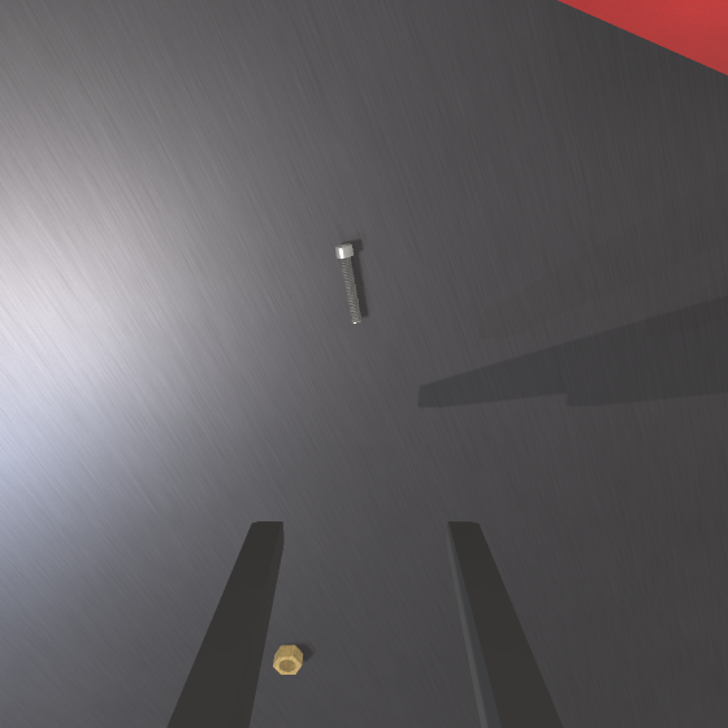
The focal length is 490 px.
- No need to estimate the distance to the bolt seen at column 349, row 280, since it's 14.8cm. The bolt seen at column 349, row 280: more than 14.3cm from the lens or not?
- Yes
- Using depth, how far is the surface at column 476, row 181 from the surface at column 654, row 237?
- ~5.8cm
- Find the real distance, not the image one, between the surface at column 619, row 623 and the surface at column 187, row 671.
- ~18.7cm
